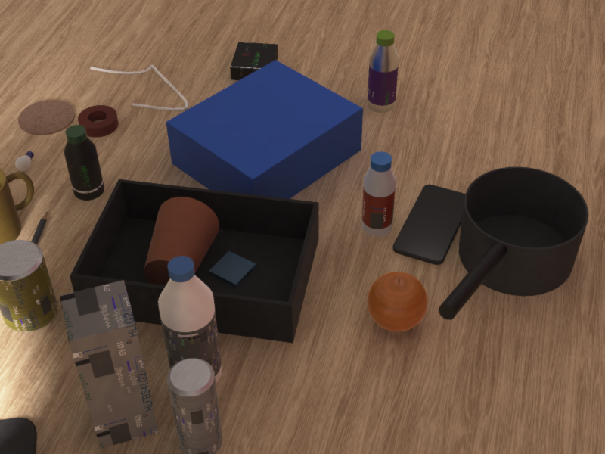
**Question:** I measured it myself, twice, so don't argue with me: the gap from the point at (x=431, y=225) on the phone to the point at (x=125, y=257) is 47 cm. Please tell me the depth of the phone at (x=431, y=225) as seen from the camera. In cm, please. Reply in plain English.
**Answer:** That's 141.5 cm.

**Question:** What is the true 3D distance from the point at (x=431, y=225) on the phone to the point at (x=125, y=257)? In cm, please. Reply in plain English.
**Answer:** Straight line: 47 cm.

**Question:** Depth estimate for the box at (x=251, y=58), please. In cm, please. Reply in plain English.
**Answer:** 171.7 cm from the camera.

